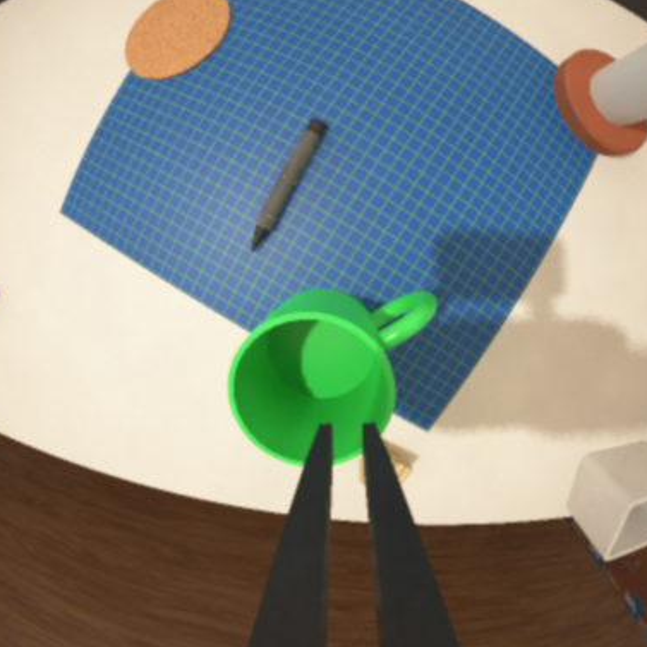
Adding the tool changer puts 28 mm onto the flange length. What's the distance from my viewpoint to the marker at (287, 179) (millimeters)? 214
